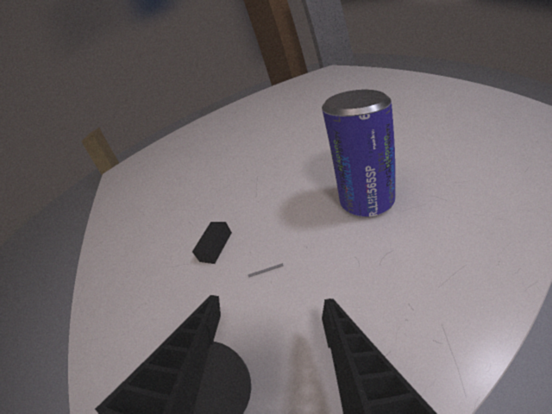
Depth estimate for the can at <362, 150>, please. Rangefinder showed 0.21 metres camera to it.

0.21 metres from the camera.

